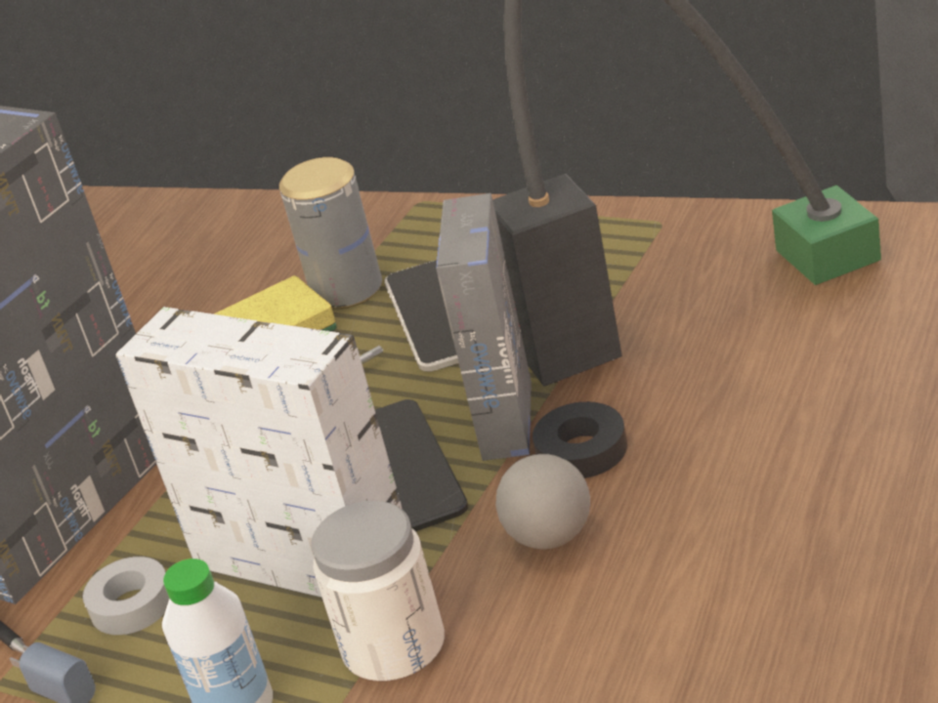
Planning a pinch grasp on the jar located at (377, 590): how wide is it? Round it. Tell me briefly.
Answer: Approximately 7cm.
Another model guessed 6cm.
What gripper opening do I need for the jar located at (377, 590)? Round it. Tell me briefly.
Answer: I'd put it at 7cm.
